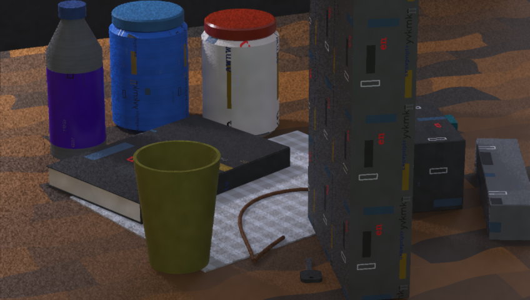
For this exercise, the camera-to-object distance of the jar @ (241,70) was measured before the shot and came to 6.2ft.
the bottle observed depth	6ft
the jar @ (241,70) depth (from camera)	6.2ft
